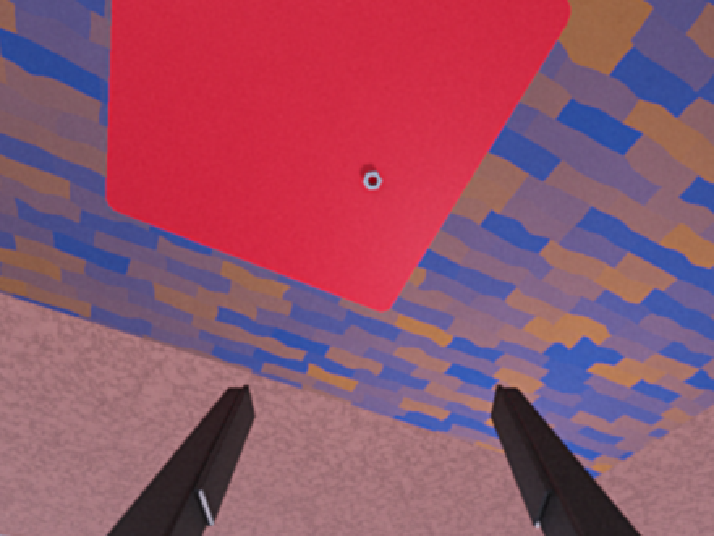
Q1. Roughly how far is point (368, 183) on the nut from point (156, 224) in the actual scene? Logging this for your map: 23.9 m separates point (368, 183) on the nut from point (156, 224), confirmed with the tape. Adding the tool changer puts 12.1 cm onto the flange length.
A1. That 23.9 m doesn't fit this picture. I'd estimate 23.9 cm.

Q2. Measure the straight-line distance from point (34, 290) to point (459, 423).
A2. About 62.2 cm

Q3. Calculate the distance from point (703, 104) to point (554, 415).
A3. About 43.7 cm

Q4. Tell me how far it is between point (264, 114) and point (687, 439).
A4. About 282.9 cm

